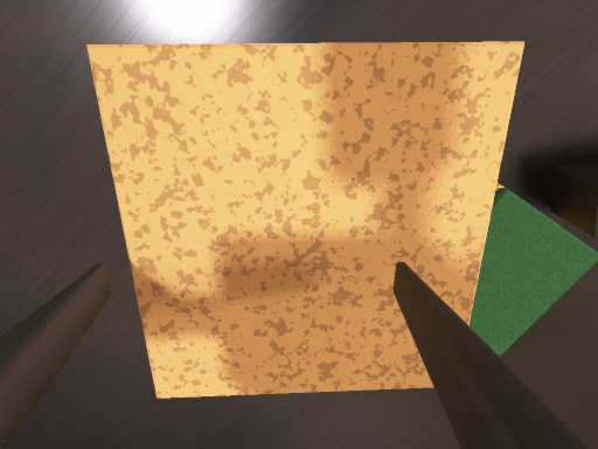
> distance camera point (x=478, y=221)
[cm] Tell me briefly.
Point (x=478, y=221) has a depth from the camera of 11.9cm.
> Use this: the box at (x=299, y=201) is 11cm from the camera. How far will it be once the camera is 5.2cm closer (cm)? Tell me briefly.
It works out to 5.8cm.
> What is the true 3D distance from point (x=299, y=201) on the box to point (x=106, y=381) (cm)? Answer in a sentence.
In the real scene, point (x=299, y=201) on the box and point (x=106, y=381) are separated by 21.3cm, point to point.
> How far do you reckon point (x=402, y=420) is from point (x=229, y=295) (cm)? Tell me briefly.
Straight-line distance, point (x=402, y=420) to point (x=229, y=295): 21.3cm.
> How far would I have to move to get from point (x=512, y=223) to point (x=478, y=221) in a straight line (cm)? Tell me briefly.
Between point (x=512, y=223) and point (x=478, y=221), the distance is 8.4cm.
